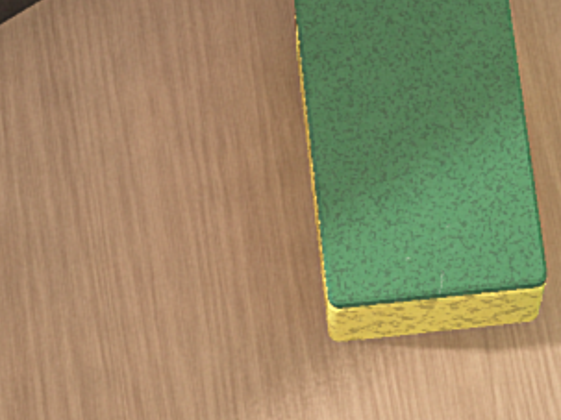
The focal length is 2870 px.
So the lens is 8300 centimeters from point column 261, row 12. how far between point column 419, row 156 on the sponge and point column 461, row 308 Roughly 4.2 centimeters.
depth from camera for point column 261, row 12 It looks closer to 80.5 centimeters, so I'd double-check that 8300 centimeters.
